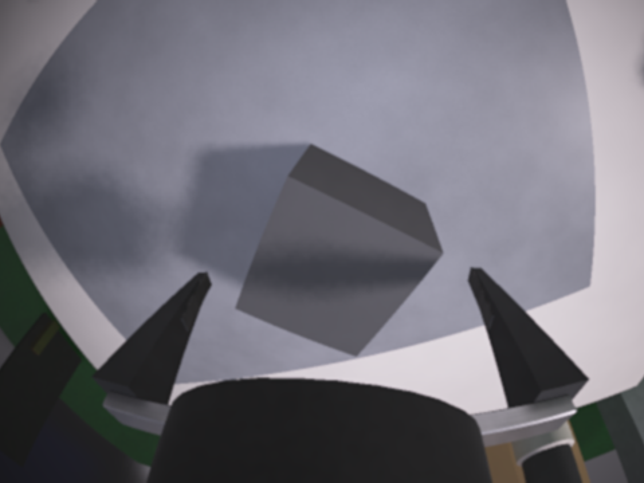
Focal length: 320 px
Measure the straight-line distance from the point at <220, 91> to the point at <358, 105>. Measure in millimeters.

66 millimeters.

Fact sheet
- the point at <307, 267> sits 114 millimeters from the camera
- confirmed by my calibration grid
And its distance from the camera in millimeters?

114 millimeters.

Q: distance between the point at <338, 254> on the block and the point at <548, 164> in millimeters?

108 millimeters.

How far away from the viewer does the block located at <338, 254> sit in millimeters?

109 millimeters.

